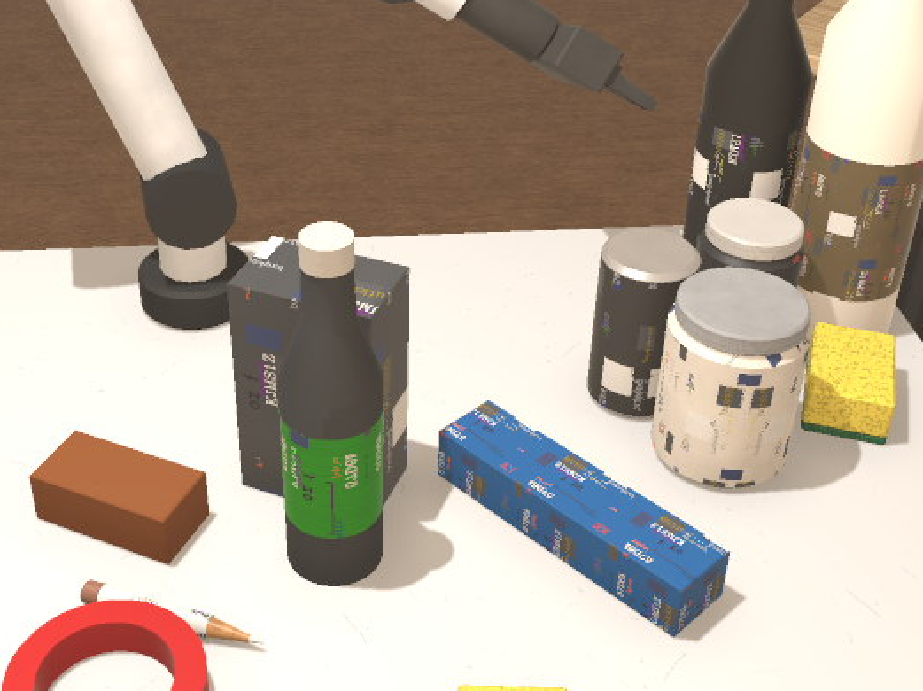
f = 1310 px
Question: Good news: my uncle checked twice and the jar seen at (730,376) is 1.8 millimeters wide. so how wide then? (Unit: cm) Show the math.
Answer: 1.8 millimeters can't be right, so I'll go by the picture.
Depth ≈ 83.0 cm
Opposite edges: (662, 367), (799, 387)
Size in the image = √((799 − 662)² + (387 − 367)²) = 138 px
Actual size = depth × size in the image ÷ focal length = 83.0 × 138 ÷ 1310 = 8.7 cm
